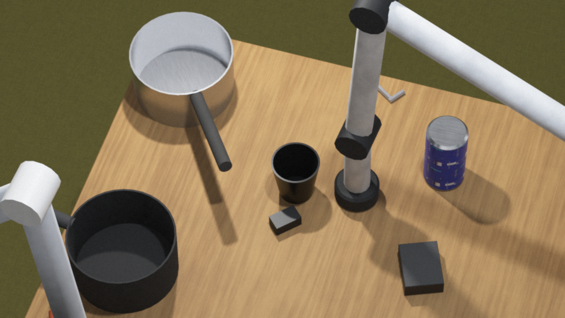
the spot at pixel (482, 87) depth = 264 cm.
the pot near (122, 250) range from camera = 301 cm.
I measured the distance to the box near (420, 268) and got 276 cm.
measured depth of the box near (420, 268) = 276 cm.
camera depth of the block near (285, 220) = 282 cm.
